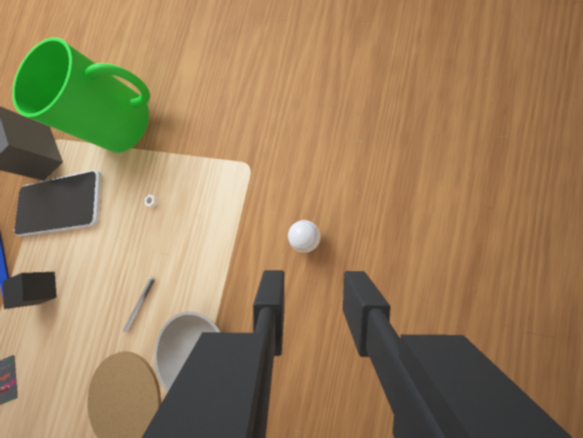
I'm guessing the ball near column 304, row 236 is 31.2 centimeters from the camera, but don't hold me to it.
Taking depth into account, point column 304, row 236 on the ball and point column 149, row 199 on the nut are 20.5 centimeters apart.
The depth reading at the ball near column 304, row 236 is 22.4 centimeters.
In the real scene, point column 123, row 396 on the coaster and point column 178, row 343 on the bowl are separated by 9.1 centimeters, point to point.
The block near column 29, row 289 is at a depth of 31.5 centimeters.
